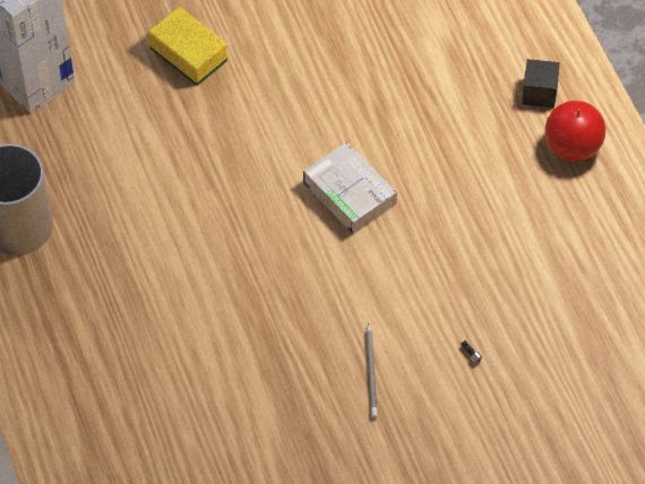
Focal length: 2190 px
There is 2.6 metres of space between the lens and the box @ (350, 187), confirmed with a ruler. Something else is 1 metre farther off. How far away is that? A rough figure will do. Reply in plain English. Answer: Going by the figure you gave, it's 3.6 metres.
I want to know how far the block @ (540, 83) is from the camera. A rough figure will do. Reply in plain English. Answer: 2.7 metres from the camera.
